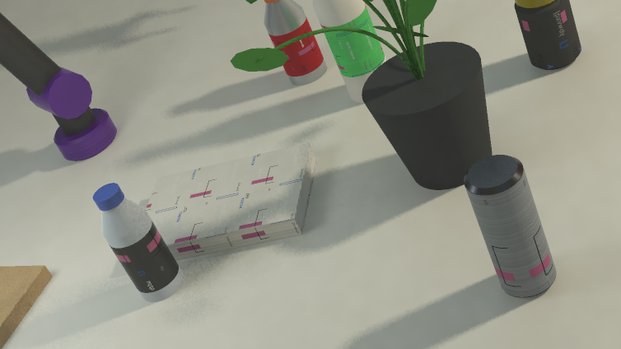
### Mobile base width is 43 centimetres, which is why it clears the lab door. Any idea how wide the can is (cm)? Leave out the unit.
5.2

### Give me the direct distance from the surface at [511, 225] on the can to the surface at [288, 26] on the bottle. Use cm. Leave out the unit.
56.2

